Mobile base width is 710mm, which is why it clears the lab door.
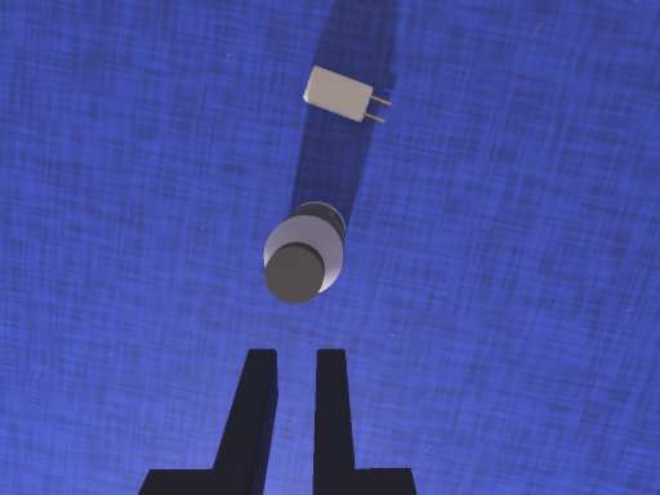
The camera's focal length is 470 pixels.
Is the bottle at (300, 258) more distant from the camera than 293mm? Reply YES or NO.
NO
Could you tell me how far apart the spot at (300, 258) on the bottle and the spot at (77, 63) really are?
Roughly 257mm.
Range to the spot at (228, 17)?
The depth is 342mm.
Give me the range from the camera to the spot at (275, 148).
The depth is 360mm.
